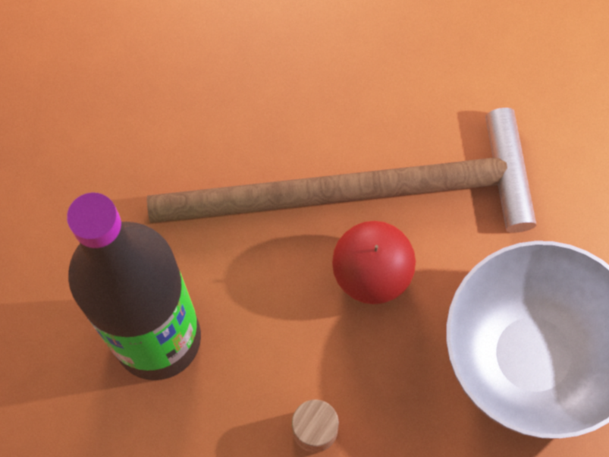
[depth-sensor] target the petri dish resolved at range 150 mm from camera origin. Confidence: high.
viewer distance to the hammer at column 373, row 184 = 981 mm
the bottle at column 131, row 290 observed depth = 751 mm
